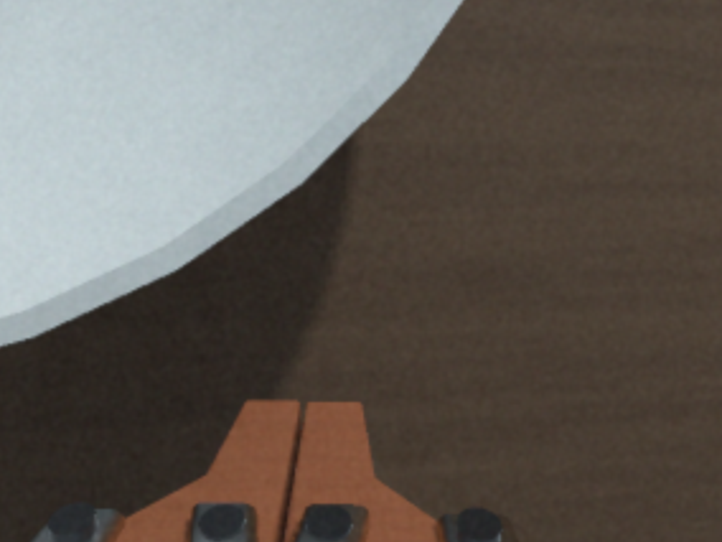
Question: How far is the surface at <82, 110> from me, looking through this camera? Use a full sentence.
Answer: The distance from the camera to the surface at <82, 110> is 10.3cm.

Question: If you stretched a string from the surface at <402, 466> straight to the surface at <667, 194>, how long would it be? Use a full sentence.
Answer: In the real scene, the surface at <402, 466> and the surface at <667, 194> are separated by 7.4cm, point to point.

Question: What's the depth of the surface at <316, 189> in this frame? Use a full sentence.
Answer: The distance from the camera to the surface at <316, 189> is 12.7cm.

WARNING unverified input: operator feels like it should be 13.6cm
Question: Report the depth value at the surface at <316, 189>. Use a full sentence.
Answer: Relative to the camera, the surface at <316, 189> sits at a depth of 12.7cm.

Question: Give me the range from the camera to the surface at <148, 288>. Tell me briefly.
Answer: The scene depth at the surface at <148, 288> is 12.6cm.

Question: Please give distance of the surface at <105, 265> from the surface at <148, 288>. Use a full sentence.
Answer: The direct distance between the surface at <105, 265> and the surface at <148, 288> works out to 4.7cm.

